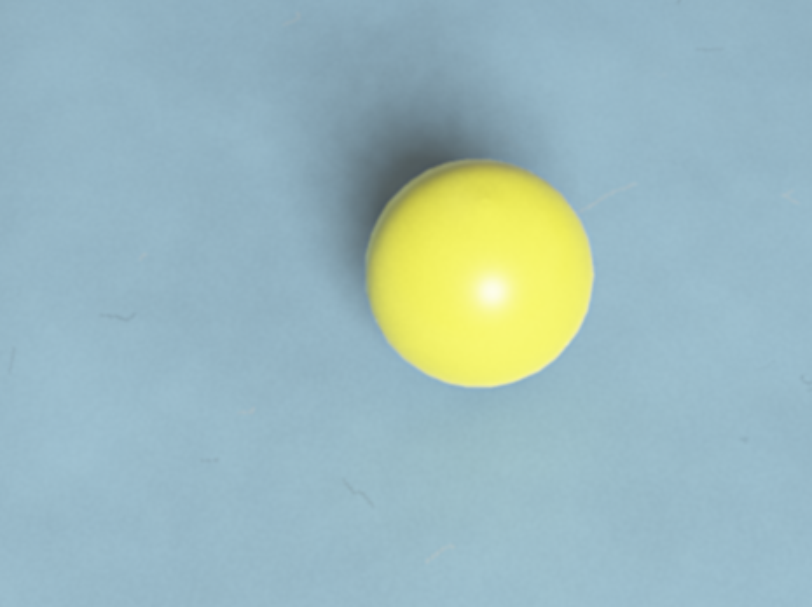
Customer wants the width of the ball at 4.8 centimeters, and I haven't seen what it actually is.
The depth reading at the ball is 25.7 centimeters.
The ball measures 3.8 centimeters across.
